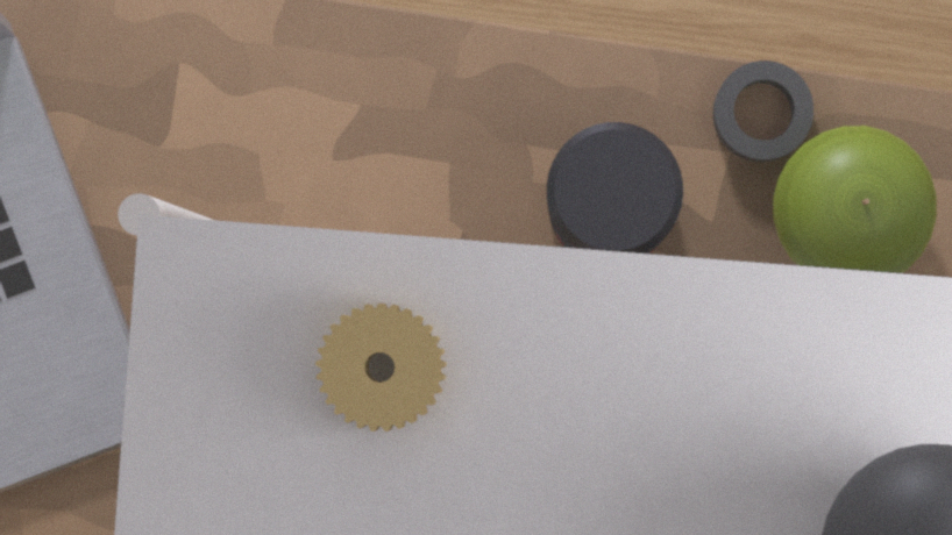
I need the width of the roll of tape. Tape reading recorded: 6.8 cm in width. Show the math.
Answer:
Actual size = 6.8 cm, as given
Answer: 6.8 cm
